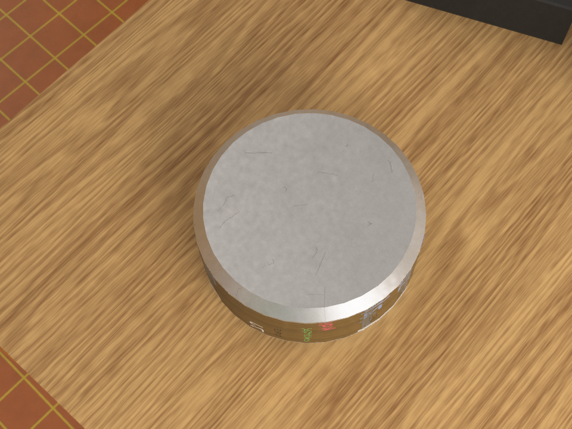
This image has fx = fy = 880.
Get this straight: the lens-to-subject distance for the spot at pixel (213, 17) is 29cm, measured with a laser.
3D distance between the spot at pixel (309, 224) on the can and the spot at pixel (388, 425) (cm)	6
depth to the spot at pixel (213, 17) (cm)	29
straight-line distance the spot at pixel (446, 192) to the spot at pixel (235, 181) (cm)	7
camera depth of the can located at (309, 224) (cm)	23
